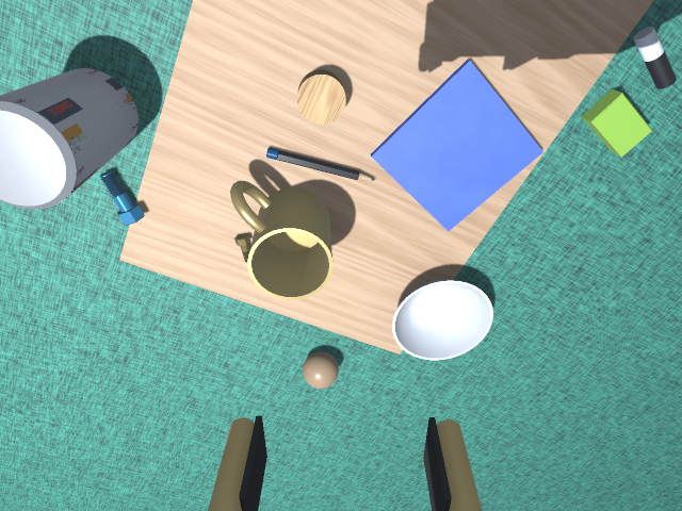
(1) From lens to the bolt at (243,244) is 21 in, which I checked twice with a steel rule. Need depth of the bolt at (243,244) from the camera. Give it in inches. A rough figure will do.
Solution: 21
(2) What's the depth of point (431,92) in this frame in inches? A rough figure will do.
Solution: 19
